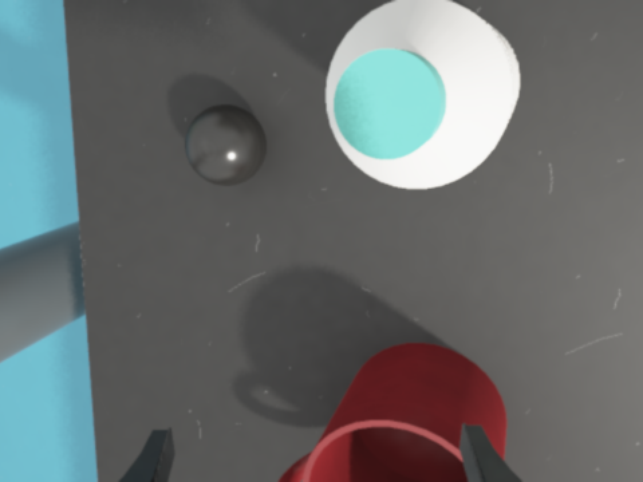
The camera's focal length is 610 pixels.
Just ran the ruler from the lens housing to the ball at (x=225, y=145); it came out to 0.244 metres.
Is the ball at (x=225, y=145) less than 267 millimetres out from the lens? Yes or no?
Yes
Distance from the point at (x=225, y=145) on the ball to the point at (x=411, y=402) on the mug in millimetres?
123 millimetres
